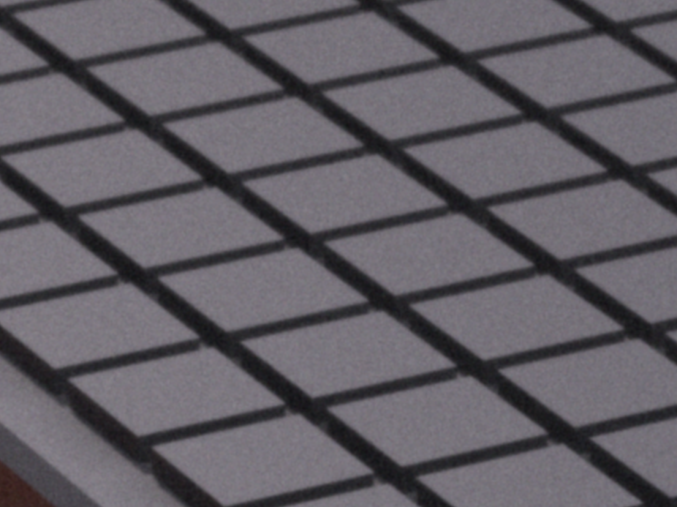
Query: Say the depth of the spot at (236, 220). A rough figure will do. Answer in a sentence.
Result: The camera depth at the spot at (236, 220) is 82 centimeters.
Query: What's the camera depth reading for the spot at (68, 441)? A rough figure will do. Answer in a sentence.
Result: The range from the camera to the spot at (68, 441) is 78 centimeters.
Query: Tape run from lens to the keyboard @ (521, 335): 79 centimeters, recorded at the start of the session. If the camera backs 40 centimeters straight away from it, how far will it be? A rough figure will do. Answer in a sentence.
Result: That comes to 119 centimeters.
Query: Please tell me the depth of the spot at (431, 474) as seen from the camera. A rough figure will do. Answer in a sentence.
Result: Seen from the camera, the spot at (431, 474) lies at a depth of 76 centimeters.
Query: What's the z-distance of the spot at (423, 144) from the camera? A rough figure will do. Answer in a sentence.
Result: The range from the camera to the spot at (423, 144) is 84 centimeters.
